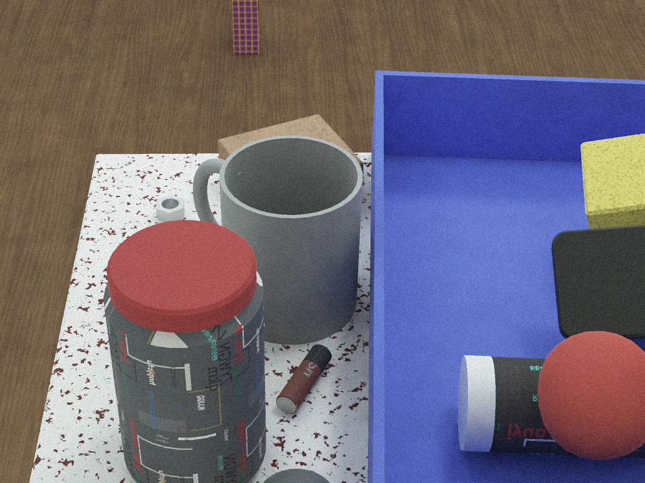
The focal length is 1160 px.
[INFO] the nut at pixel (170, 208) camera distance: 0.853 m
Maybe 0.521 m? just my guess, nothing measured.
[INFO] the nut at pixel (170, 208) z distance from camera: 0.853 m
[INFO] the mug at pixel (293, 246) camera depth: 0.693 m
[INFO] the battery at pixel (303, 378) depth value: 0.7 m
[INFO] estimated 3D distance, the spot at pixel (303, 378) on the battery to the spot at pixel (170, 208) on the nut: 0.212 m
